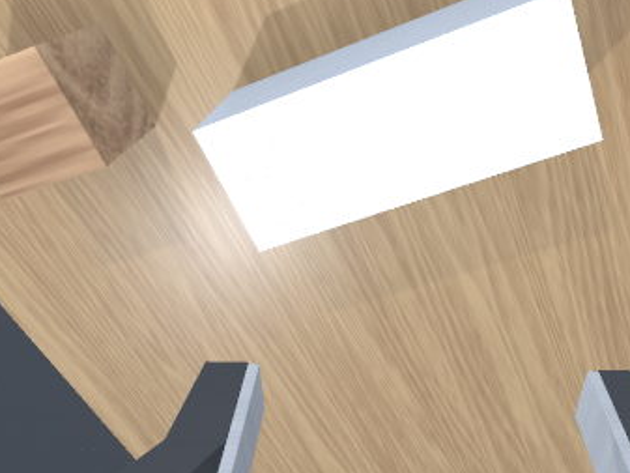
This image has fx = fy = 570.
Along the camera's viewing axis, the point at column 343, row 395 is 323 millimeters out.
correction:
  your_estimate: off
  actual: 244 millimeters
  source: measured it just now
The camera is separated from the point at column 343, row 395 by 244 millimeters.
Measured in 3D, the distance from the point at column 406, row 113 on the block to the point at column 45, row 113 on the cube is 96 millimeters.
